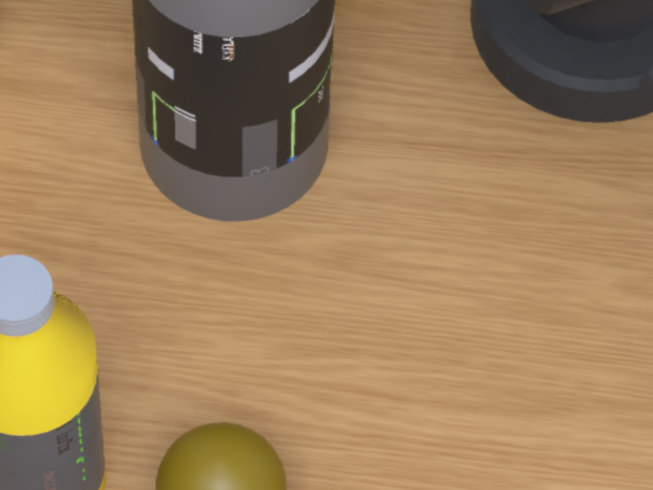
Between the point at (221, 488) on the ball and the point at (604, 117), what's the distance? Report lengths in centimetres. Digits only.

28

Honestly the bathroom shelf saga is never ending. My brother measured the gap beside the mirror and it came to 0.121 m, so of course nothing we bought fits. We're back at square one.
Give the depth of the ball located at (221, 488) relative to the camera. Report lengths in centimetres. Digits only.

147

